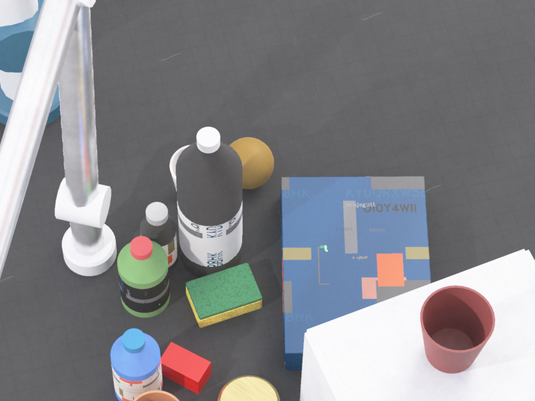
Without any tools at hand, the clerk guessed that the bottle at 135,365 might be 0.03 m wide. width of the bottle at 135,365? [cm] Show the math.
Depth: about 255.3 cm
Opposite edges: (112, 370), (160, 364)
Size in the image = sqrt((160 - 112)^2 + (370 - 364)^2) = 48 px
Focal length: about 1940 px
Physical size = depth * size in the image / focal length = 255.3 * 48 / 1940 = 6.3 cm
